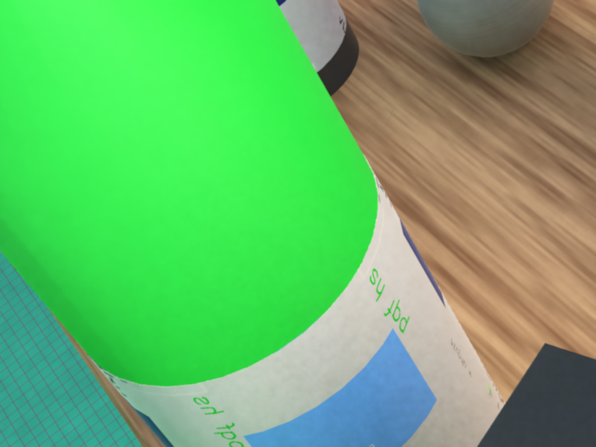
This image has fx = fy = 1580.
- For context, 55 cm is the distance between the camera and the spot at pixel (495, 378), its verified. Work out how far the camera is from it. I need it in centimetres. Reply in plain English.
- The spot at pixel (495, 378) sits 55 cm from the camera.
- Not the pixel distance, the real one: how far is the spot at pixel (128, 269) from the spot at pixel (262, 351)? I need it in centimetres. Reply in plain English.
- The 3D distance between the spot at pixel (128, 269) and the spot at pixel (262, 351) comes to 4.3 cm.
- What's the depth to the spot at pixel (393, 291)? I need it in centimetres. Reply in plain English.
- The range from the camera to the spot at pixel (393, 291) is 40.1 cm.
